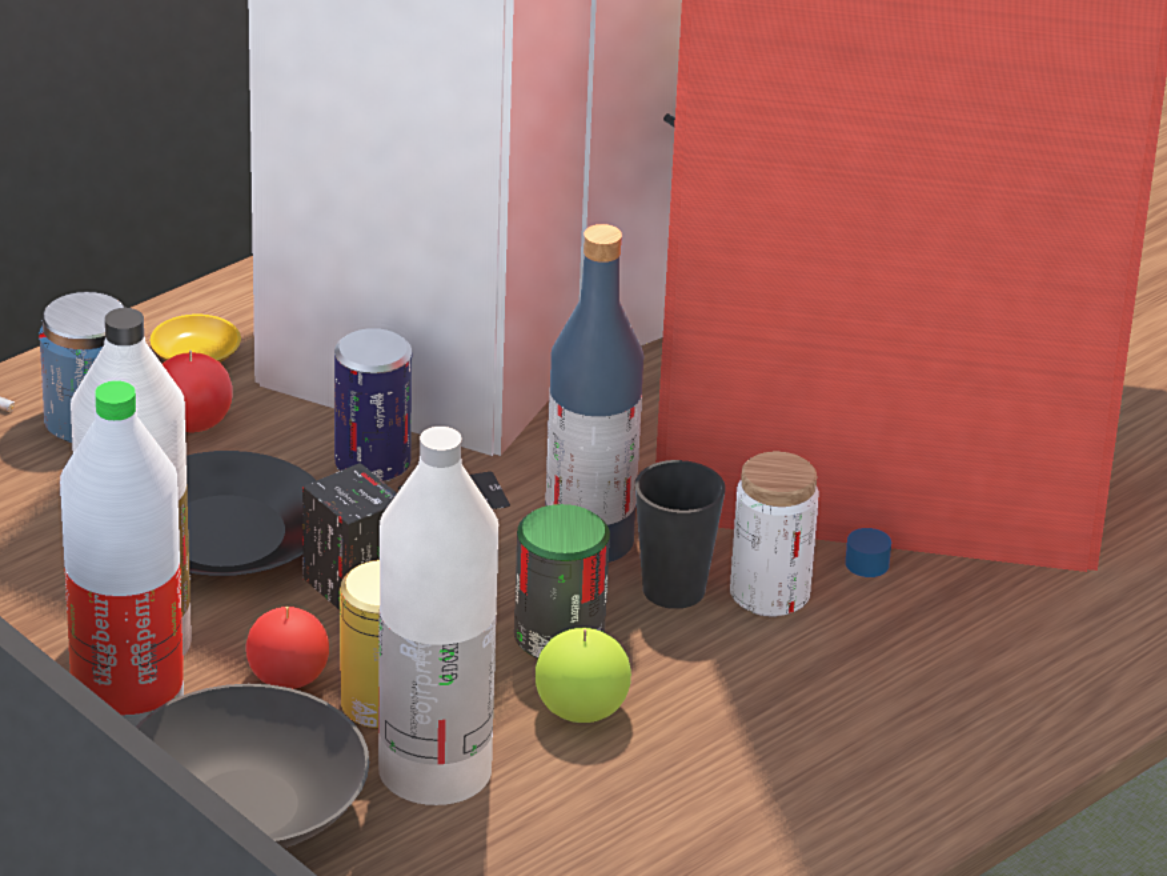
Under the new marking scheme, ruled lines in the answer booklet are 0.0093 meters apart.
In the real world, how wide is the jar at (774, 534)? 0.07 meters.
